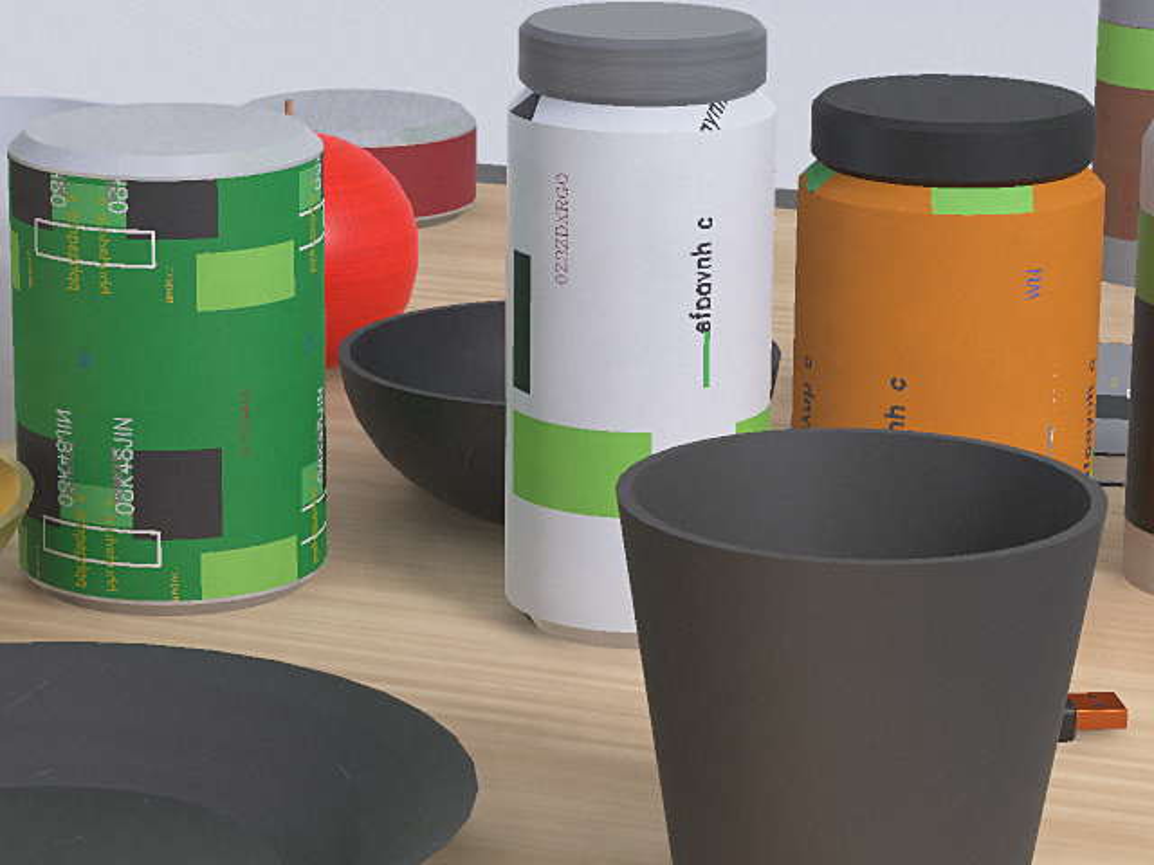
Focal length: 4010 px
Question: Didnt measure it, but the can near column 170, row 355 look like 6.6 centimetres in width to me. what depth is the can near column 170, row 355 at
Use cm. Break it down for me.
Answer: Physical size ≈ 7.3 cm
Edges: (13, 360), (323, 358)
Size in pixels = √((323 − 13)² + (360 − 358)²) = 310 px
Distance from the camera = focal length × physical size / size in pixels = 4010 × 7.3 / 310 = 94.4 cm
